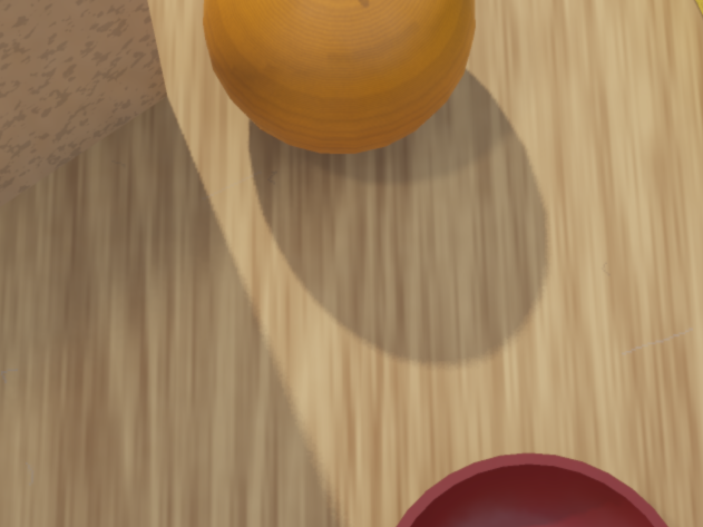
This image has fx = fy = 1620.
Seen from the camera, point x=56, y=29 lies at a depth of 399 millimeters.
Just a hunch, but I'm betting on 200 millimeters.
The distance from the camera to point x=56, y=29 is 399 millimeters.
